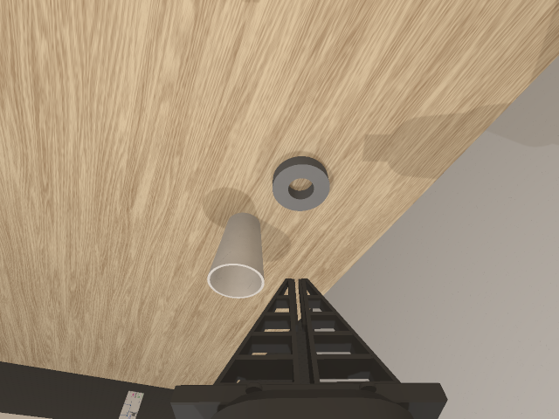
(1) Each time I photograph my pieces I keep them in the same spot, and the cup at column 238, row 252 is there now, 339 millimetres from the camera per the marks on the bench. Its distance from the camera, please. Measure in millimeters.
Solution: 339 millimetres.
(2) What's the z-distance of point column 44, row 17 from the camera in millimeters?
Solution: 261 millimetres.
